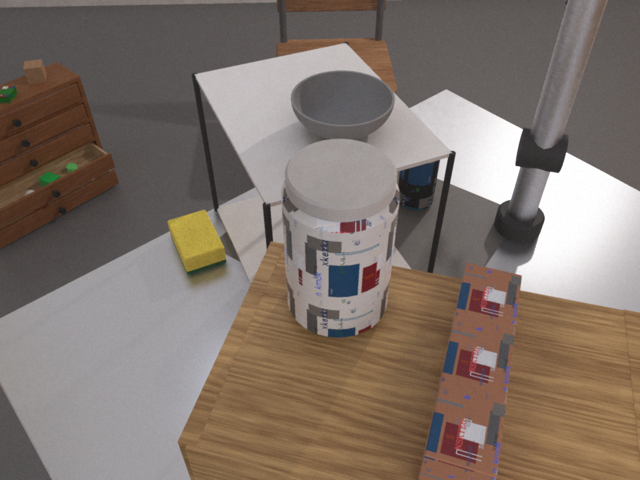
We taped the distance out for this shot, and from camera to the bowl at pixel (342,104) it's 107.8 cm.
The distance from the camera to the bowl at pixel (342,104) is 107.8 cm.
